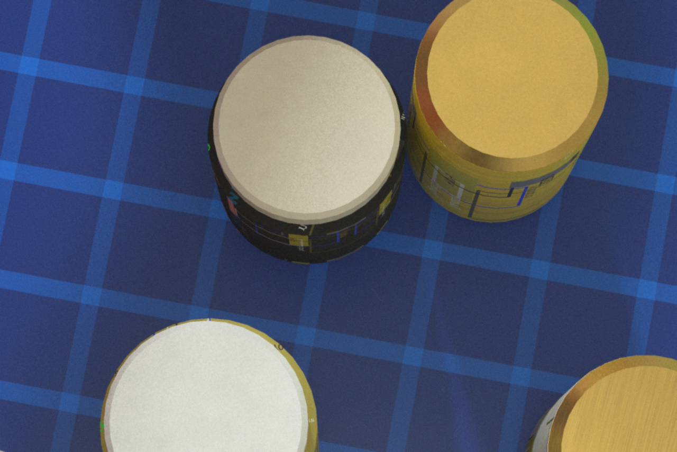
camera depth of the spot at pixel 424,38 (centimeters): 87
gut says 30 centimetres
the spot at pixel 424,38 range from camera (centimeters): 87
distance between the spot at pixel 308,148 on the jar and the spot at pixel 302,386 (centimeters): 9.1
